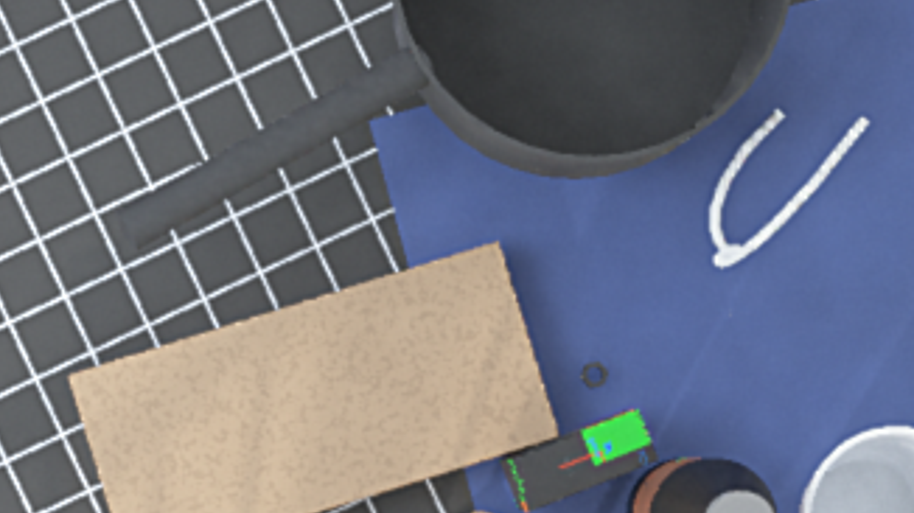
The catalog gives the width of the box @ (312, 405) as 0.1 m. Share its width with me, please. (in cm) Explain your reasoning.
Real size = 10.0 cm (given)
There's nothing to calculate: the width is 10.0 cm.
